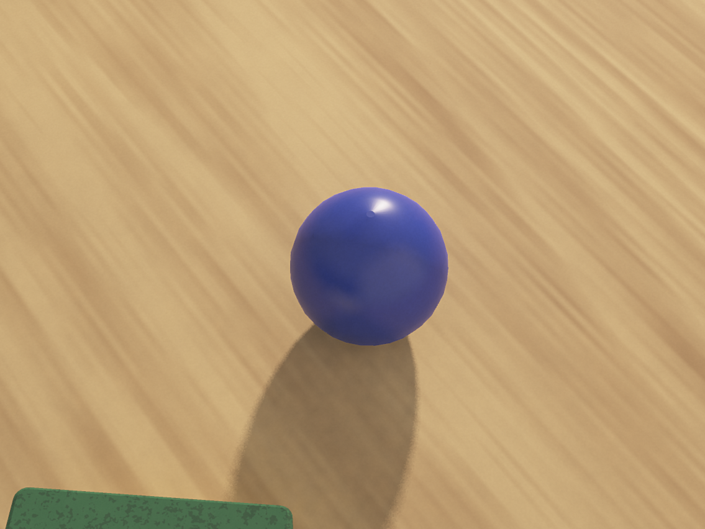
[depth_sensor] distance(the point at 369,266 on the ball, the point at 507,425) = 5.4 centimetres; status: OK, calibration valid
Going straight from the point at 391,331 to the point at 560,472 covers 5.3 centimetres.
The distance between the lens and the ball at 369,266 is 33.2 centimetres.
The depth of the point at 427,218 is 34.5 centimetres.
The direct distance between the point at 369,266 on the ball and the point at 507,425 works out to 5.4 centimetres.
